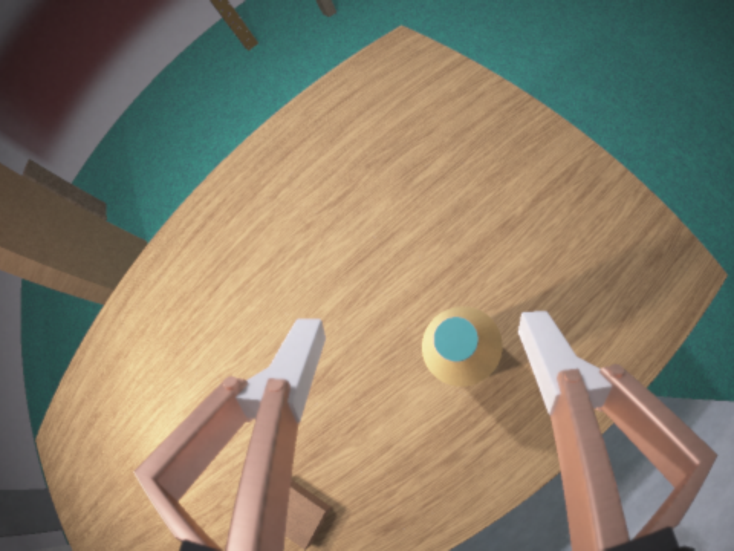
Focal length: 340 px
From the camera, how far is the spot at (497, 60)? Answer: About 1.555 metres
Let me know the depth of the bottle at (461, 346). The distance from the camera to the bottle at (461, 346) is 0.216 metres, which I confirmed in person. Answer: 0.216 metres
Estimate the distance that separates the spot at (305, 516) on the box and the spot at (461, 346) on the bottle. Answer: About 0.375 metres
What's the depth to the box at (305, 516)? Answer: About 0.395 metres
